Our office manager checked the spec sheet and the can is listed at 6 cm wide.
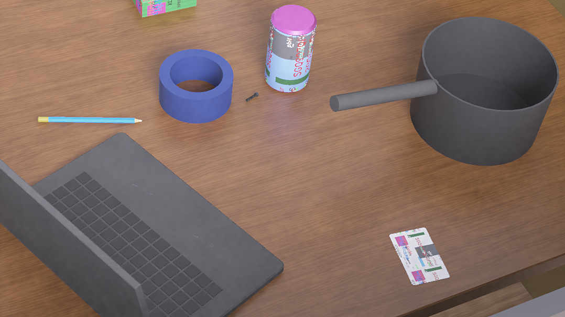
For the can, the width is 6 cm.
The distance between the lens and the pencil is 143 cm.
